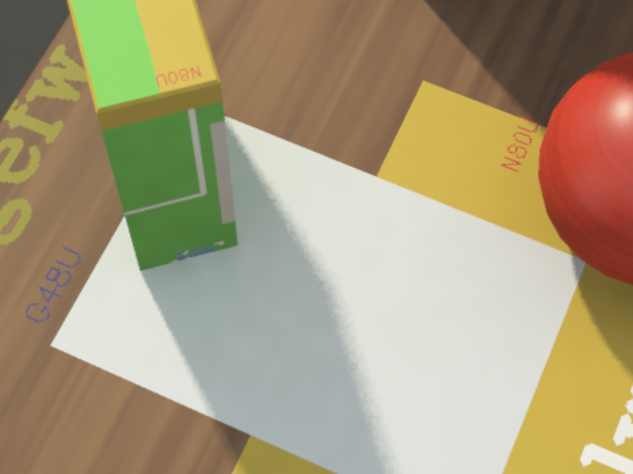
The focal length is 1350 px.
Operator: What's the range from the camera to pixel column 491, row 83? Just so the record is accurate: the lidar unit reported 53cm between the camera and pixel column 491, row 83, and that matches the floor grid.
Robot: That's 53cm.
